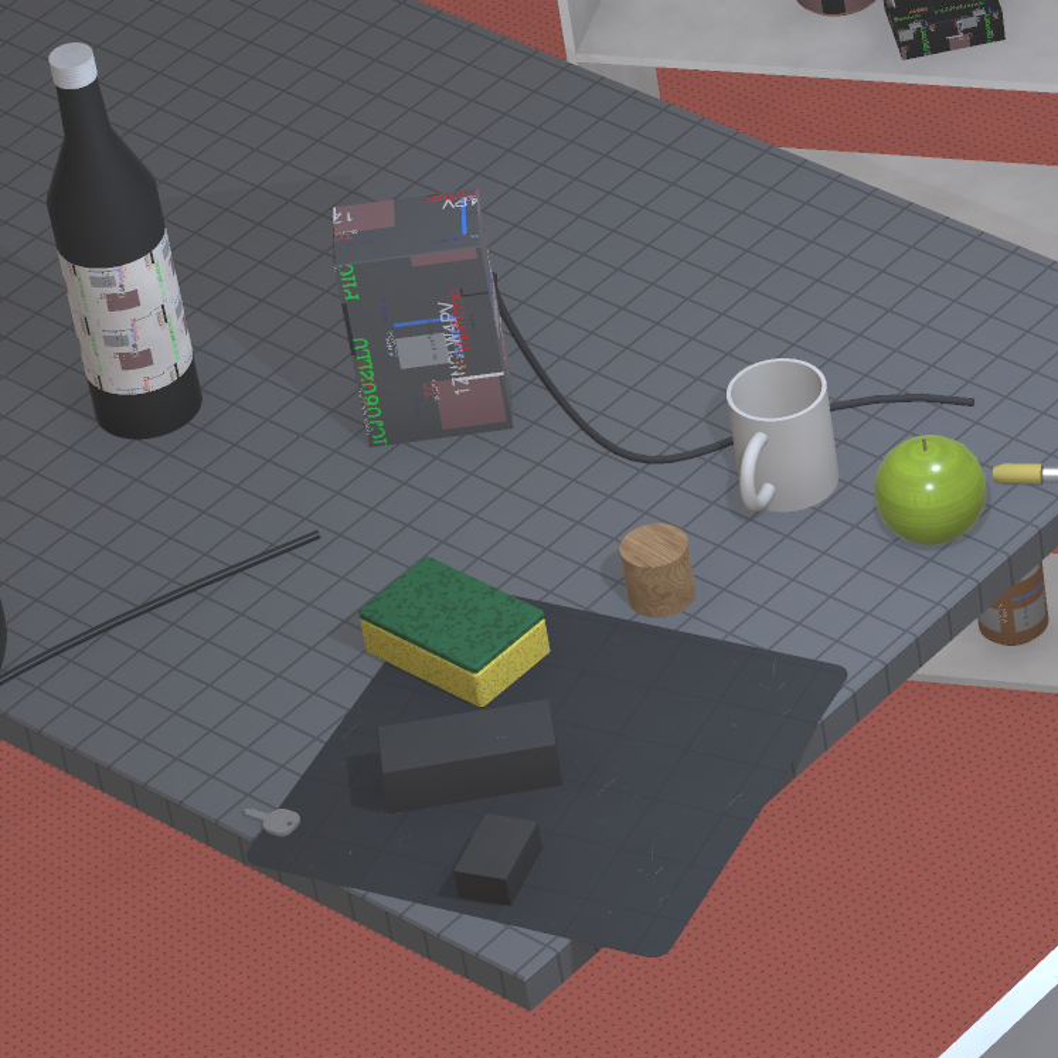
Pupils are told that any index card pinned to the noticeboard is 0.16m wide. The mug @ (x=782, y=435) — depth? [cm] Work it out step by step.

Actual size ≈ 6.6 cm
Opposite edges: (734, 442), (831, 428)
Apparent size = sqrt((831 - 734)^2 + (442 - 428)^2) = 98 px
Focal length ≈ 6590 px
Depth = focal length * actual size / apparent size = 6590 * 6.6 / 98 = 443.8 cm
